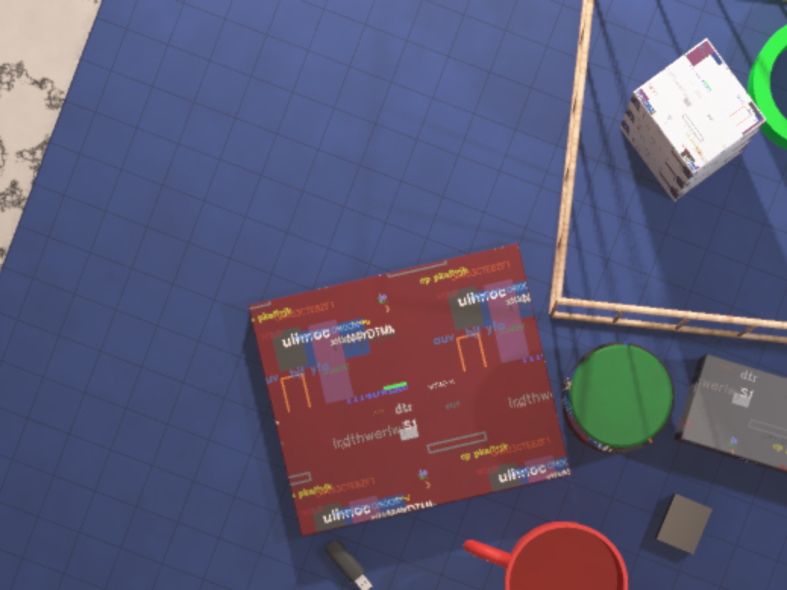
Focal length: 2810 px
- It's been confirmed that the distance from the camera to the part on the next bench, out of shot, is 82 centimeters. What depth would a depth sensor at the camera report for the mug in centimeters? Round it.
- 221 centimeters.
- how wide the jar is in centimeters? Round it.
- 8 centimeters.
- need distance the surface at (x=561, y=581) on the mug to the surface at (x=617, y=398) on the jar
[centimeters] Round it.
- 18 centimeters.
